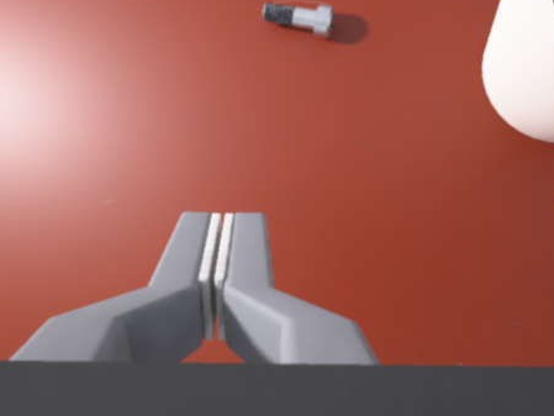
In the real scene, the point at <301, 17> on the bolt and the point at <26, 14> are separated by 13.1 centimeters, point to point.
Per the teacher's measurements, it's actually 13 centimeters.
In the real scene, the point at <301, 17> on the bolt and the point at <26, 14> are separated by 13 centimeters, point to point.
